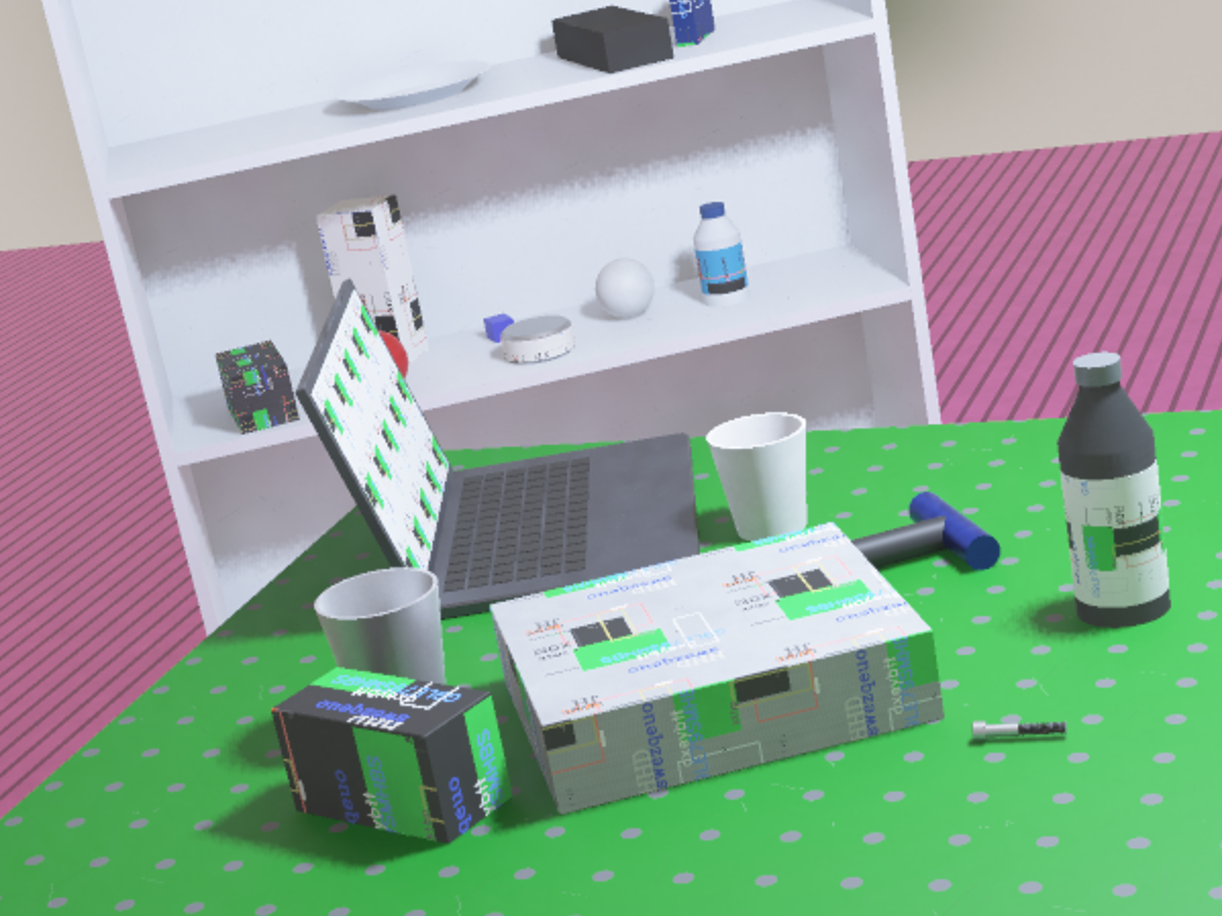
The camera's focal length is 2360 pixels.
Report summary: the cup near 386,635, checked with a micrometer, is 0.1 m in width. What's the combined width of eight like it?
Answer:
0.8 m
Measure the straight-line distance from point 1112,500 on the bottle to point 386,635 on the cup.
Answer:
around 0.63 m
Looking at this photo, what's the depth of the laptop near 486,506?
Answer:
around 2.59 m
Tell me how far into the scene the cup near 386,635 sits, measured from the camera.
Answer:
around 2.06 m
